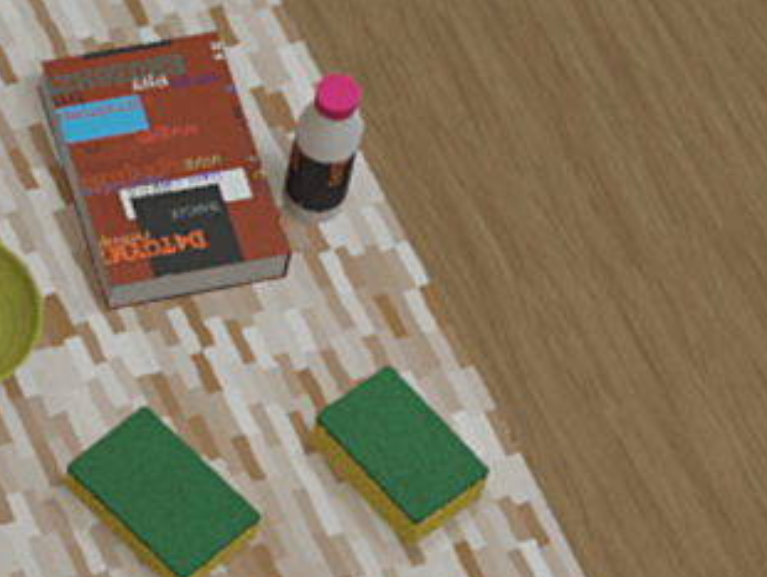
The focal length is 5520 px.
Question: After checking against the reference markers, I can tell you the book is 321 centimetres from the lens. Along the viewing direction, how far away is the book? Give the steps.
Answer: Depth = 321.0 cm (from the question)
No estimate is needed, so the answer is 321.0 cm.
